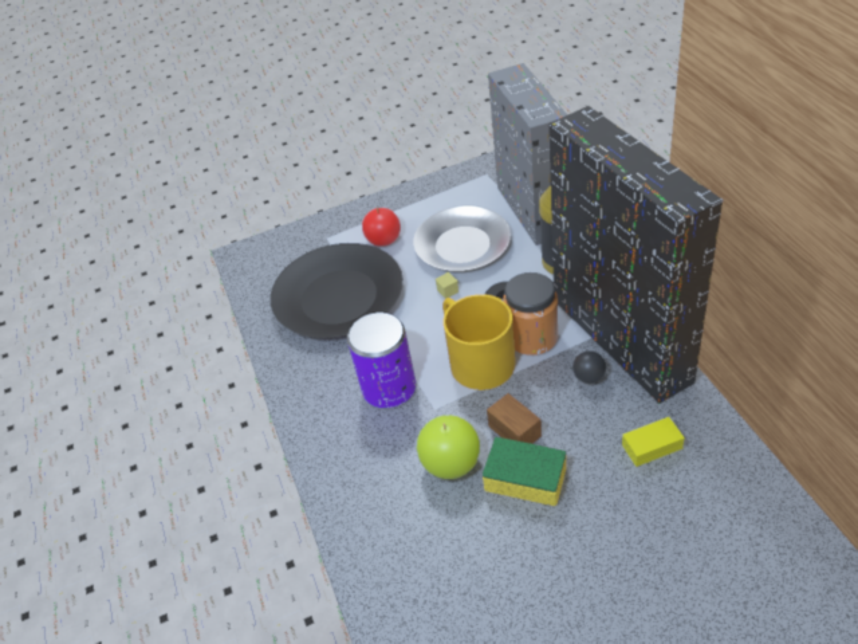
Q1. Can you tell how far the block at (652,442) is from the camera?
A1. Roughly 1030 mm

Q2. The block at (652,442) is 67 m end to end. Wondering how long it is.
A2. It looks closer to 67 mm, so I'd double-check that 67 m.

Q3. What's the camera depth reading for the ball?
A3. Roughly 1100 mm

